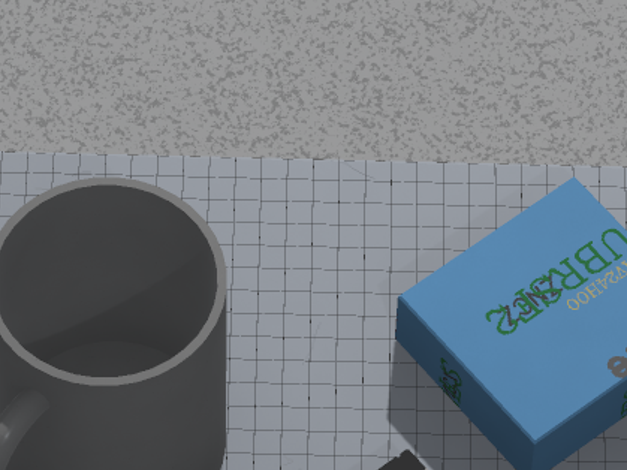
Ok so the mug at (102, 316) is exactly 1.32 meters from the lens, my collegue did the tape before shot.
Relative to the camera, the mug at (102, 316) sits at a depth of 1.32 meters.
